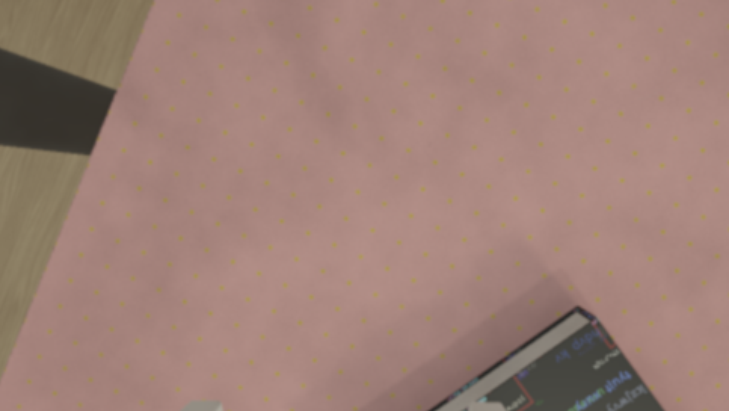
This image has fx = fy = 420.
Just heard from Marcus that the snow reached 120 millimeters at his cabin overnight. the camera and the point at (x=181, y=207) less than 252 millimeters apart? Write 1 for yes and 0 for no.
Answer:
1
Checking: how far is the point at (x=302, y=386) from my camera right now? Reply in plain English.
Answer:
About 195 millimeters from the camera.
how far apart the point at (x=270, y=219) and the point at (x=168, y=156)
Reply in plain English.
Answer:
Somewhere around 54 millimeters.
